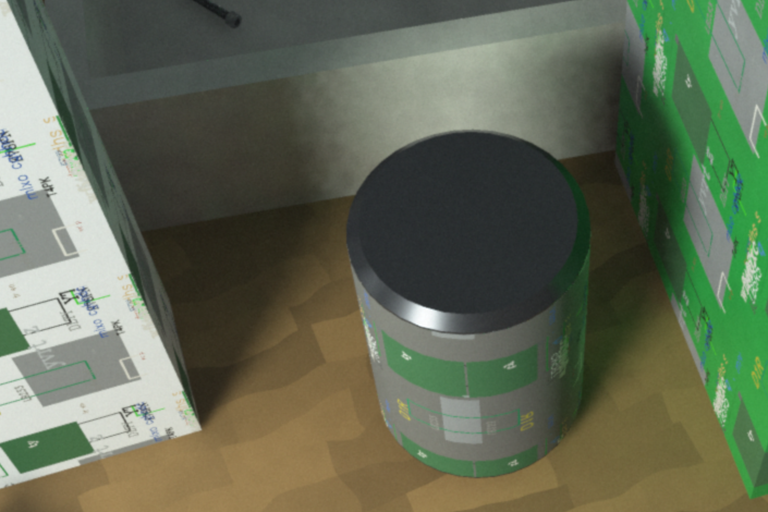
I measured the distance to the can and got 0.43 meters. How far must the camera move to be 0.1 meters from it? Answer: 0.33 meters
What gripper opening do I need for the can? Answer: 0.07 meters
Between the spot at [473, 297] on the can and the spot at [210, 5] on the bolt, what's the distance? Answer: 0.26 meters
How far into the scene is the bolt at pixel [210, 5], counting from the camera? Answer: 0.621 meters
